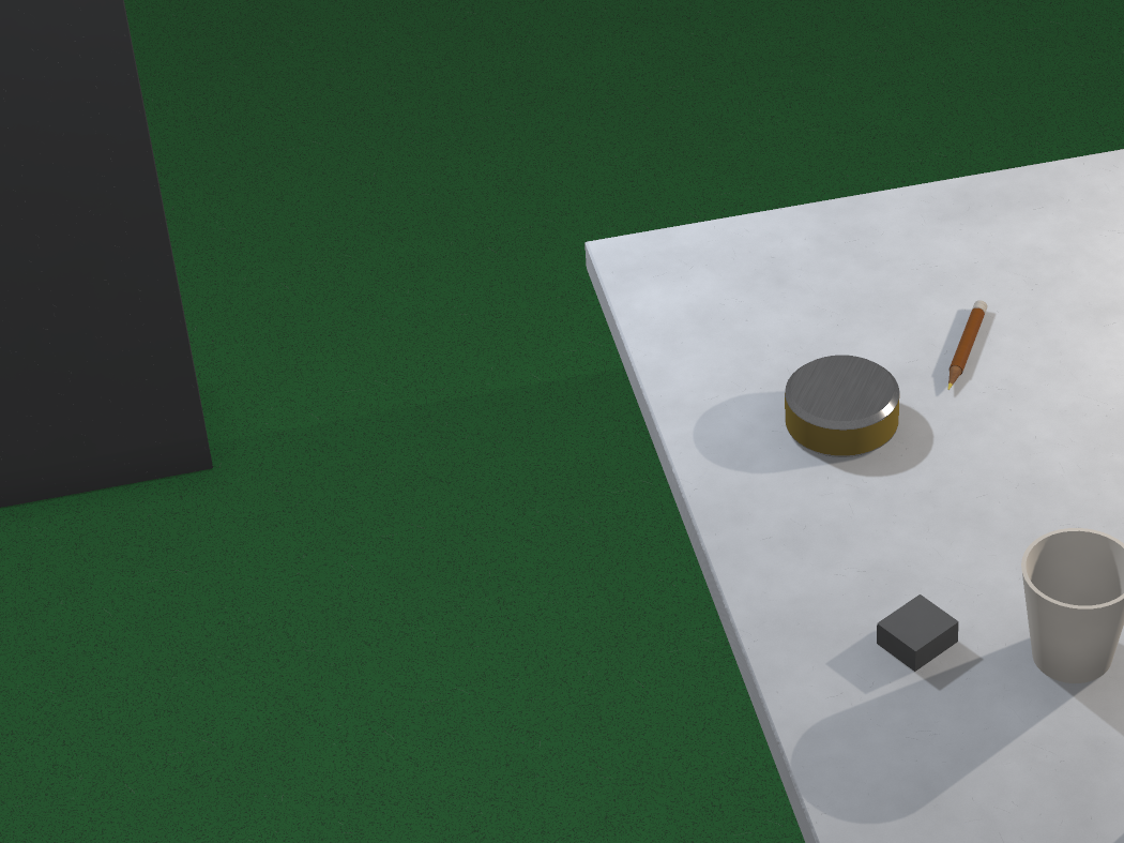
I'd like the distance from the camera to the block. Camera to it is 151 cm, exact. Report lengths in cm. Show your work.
Distance from the camera ~ 151.0 cm, as given
Answer: 151.0 cm
